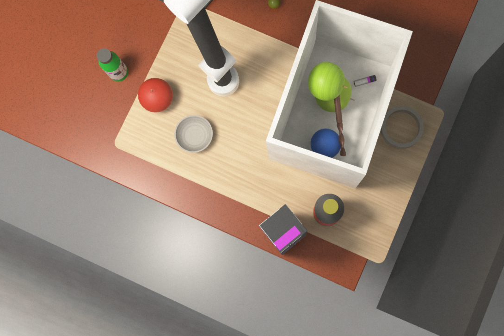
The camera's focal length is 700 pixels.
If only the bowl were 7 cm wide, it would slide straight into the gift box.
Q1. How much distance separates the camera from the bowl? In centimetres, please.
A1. 155 cm.

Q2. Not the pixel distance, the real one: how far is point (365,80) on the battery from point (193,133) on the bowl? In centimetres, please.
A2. 40 cm.

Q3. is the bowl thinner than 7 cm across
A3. No.

